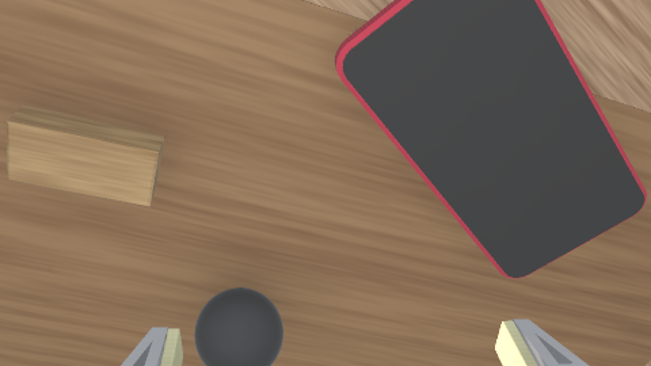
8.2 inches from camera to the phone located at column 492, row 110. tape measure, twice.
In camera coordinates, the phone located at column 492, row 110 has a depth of 8.2 inches.
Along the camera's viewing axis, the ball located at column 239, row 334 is 8.7 inches out.
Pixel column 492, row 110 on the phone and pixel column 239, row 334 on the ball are 5.5 inches apart.
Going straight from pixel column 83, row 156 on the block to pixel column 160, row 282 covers 3.3 inches.
